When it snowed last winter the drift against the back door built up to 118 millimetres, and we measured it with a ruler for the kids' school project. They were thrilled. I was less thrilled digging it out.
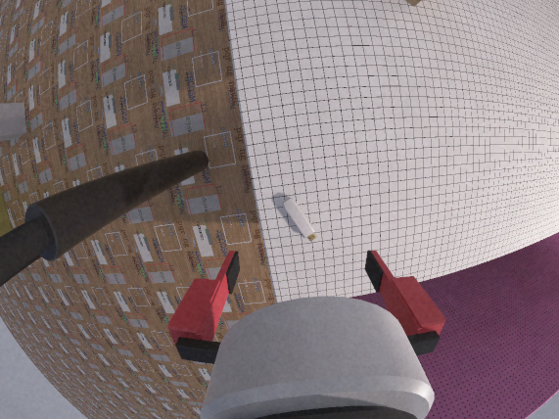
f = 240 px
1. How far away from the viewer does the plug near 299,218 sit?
Somewhere near 226 millimetres.
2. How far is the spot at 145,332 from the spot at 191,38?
About 1643 millimetres apart.
